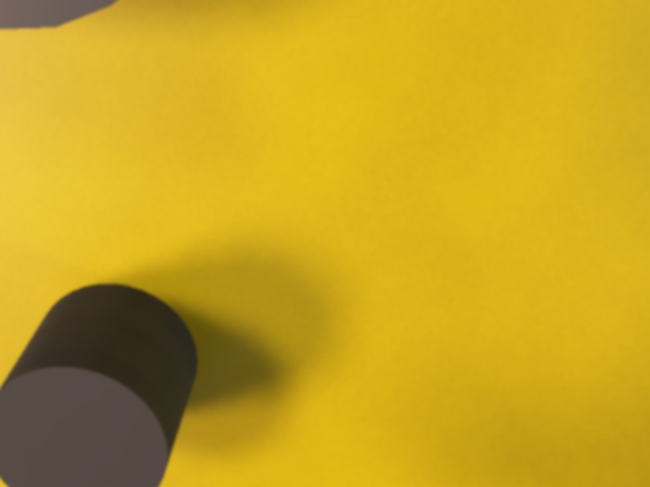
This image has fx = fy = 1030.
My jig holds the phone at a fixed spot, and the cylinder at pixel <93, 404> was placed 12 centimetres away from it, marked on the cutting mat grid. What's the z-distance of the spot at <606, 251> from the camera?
13.2 centimetres
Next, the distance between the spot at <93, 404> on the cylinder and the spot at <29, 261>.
2.7 centimetres
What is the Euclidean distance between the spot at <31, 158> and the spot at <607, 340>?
7.9 centimetres
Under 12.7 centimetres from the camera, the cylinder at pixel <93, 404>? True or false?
true
